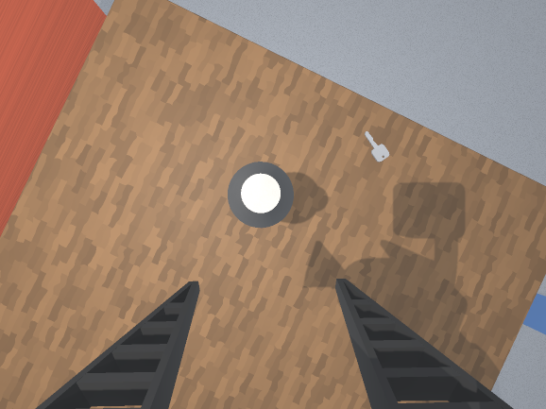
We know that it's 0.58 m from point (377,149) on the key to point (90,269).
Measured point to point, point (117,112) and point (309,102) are 0.36 m apart.
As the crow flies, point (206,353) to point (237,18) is 1.6 m.
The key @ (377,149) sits 0.47 m from the camera.
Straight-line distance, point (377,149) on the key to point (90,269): 0.58 m.
